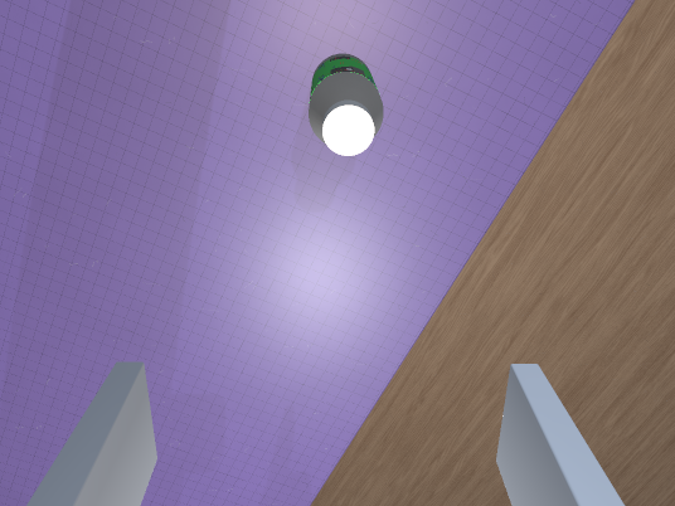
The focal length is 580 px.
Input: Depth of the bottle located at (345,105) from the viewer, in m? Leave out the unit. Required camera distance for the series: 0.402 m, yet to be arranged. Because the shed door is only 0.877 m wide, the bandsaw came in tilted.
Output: 0.324
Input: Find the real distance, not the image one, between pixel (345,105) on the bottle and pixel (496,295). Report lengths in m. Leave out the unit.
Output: 1.204
